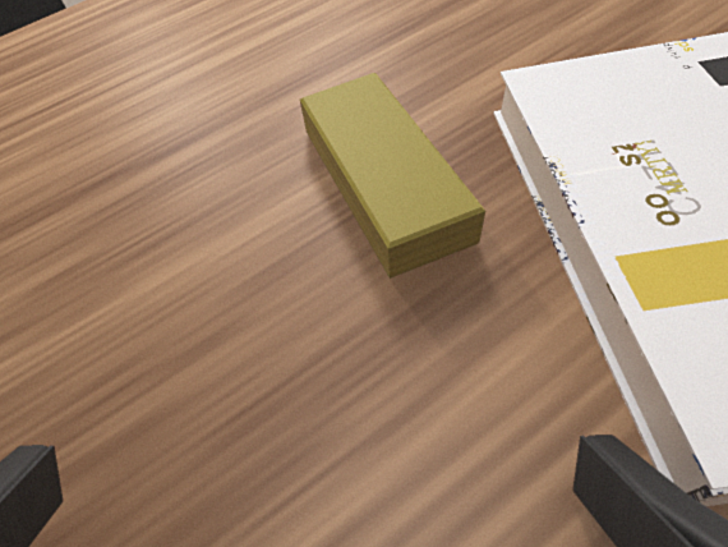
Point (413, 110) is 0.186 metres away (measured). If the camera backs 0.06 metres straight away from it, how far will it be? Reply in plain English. Going by the figure you gave, it's 0.246 metres.
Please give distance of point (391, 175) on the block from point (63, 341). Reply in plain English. Measured in 3D, the distance from point (391, 175) on the block to point (63, 341) is 0.108 metres.
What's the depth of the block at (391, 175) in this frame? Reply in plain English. The camera is separated from the block at (391, 175) by 0.144 metres.
